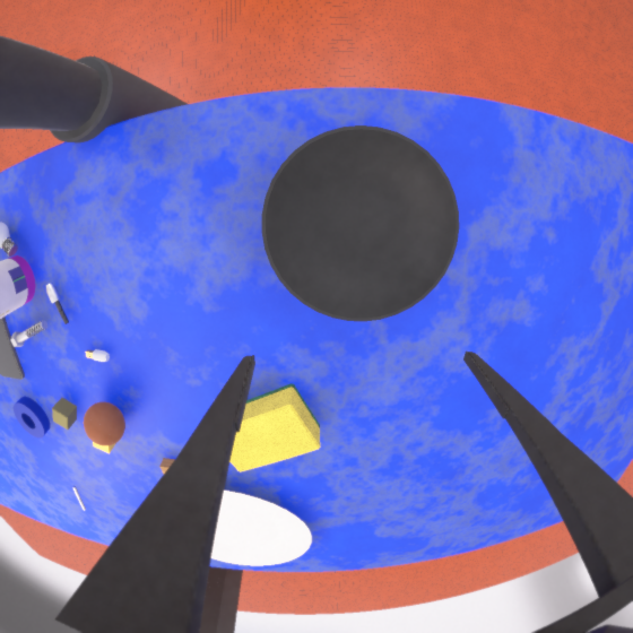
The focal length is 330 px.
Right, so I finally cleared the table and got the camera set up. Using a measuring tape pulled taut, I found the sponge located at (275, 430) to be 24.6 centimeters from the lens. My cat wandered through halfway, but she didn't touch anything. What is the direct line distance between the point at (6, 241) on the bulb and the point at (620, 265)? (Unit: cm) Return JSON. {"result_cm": 57.8}
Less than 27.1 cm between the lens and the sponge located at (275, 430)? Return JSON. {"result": true}
